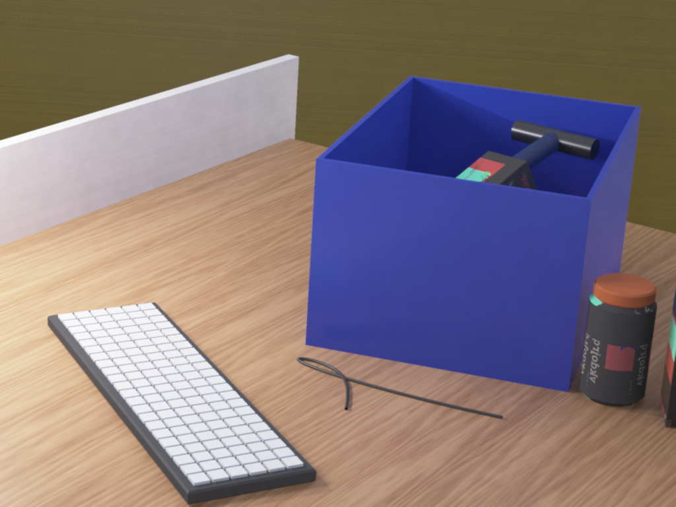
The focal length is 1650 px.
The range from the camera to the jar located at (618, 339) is 1.73 m.
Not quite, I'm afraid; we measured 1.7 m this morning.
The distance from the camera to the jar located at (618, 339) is 1.7 m.
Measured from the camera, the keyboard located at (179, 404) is 1.64 m away.
